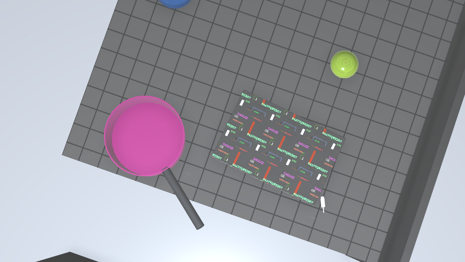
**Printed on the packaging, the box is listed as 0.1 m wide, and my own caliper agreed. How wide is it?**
0.1 m wide.

